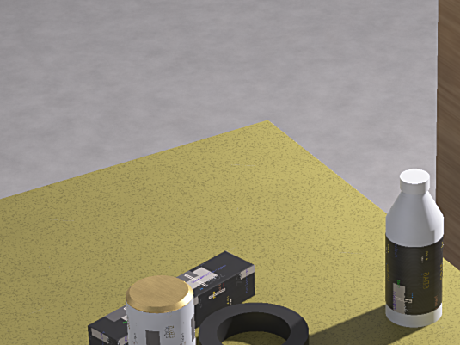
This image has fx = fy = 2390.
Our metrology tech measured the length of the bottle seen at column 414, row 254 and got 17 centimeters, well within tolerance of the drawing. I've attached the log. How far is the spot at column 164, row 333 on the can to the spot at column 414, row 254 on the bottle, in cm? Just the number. 29
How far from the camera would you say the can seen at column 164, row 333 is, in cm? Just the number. 233
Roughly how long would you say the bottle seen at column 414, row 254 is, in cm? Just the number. 17
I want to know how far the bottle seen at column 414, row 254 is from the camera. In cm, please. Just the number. 245
